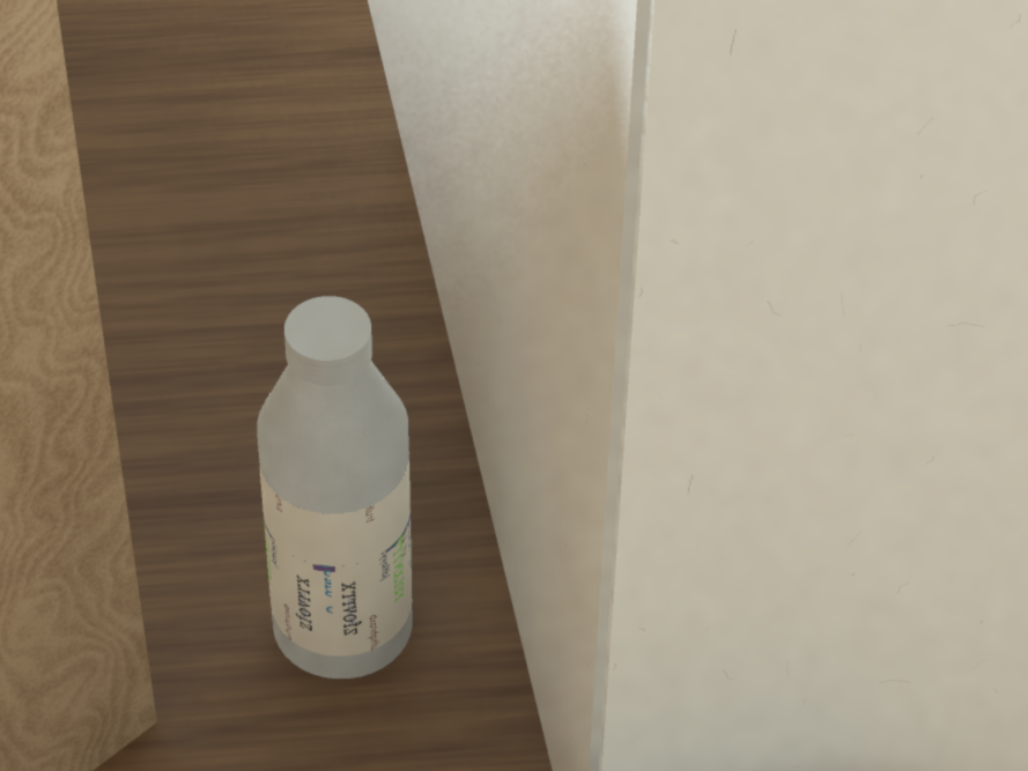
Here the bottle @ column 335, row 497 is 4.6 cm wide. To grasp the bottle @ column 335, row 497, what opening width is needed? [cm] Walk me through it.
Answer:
Real span ~ 4.6 cm (as stated)
No estimate is needed, so the answer is 4.6 cm.
